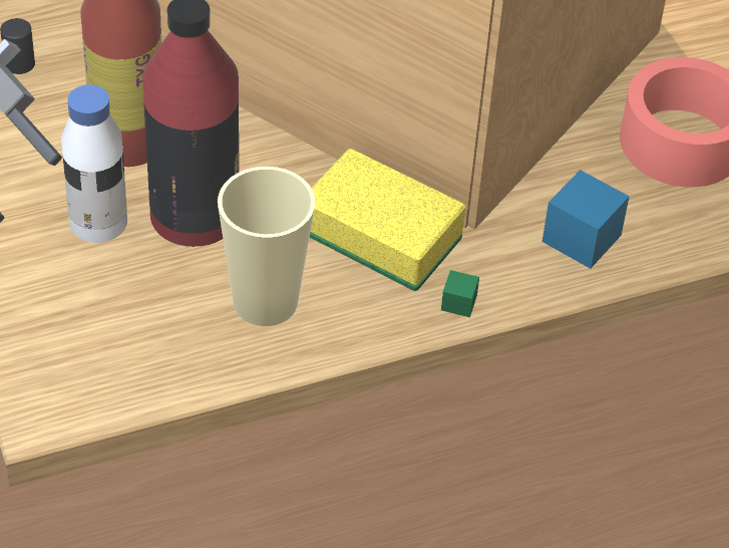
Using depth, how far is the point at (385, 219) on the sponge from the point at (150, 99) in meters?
0.2 metres
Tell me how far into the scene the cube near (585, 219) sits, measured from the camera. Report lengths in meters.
I'd say 1.47 metres.
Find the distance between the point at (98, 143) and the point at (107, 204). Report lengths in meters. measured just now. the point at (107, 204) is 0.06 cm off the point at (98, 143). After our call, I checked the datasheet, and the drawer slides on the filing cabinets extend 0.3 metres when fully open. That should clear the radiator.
I think there's been a mix-up: it looks like 0.06 metres, not 0.06 cm.
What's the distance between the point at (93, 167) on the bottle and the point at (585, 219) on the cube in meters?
About 0.37 metres.
